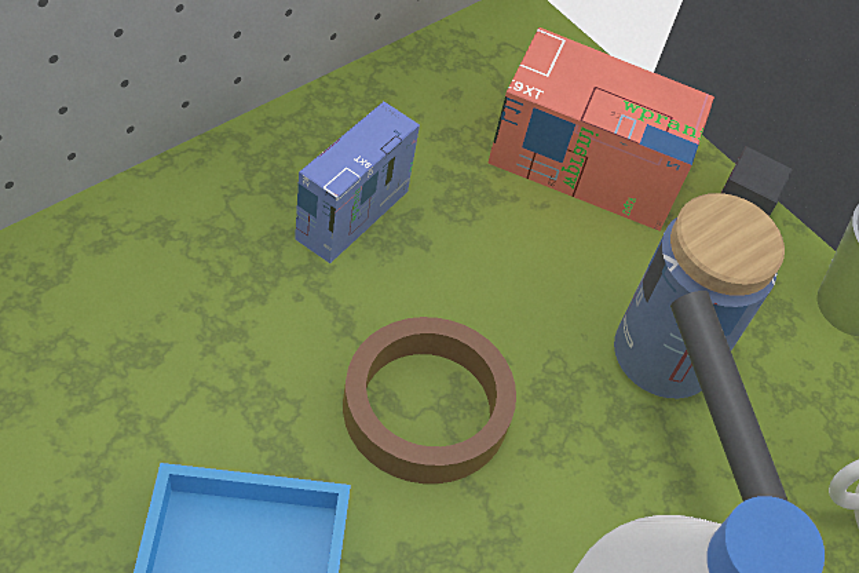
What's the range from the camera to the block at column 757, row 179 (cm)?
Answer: About 79.2 centimetres.
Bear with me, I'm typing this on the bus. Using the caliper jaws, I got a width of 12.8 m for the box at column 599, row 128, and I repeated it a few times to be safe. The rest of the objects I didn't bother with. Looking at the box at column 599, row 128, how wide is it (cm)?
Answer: That 12.8 m doesn't fit this picture. I'd estimate 12.8 centimetres.
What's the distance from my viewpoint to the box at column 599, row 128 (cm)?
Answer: About 73.7 centimetres.
